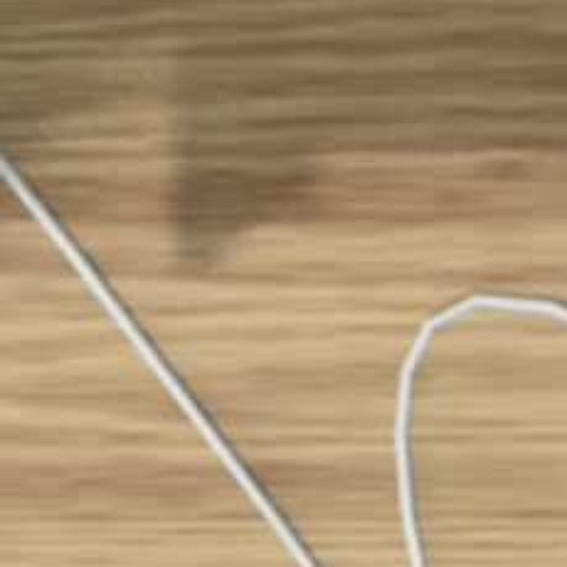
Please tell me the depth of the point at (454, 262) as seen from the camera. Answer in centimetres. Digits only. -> 21.6
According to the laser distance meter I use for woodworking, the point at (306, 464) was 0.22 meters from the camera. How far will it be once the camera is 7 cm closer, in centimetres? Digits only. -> 15
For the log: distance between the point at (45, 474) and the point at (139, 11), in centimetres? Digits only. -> 11.3
